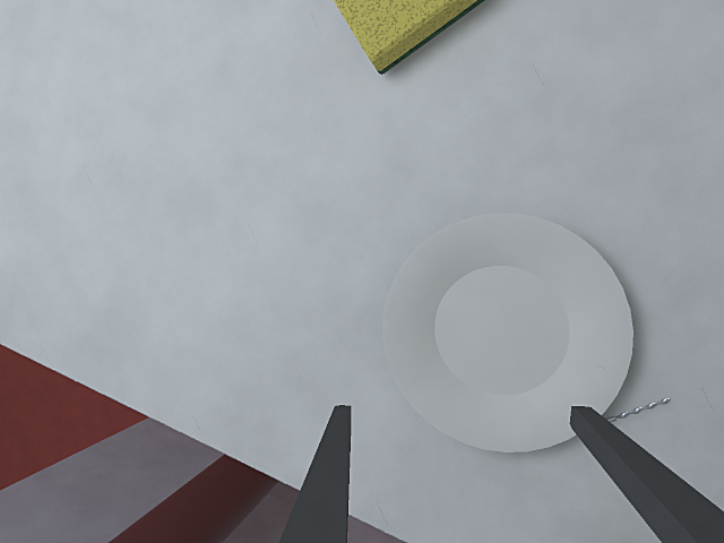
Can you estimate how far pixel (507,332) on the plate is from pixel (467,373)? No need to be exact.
That's roughly 4 cm.
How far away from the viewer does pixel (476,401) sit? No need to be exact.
It's roughly 32 cm from the lens.
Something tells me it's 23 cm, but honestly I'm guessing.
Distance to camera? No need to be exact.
About 32 cm from the camera.
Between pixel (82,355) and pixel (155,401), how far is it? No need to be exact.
Looks like 8 cm.
